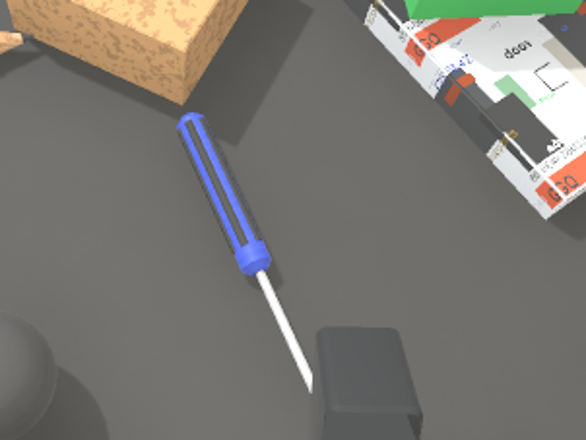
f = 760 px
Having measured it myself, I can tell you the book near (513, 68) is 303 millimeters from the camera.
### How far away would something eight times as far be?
That would be 2424 millimeters.

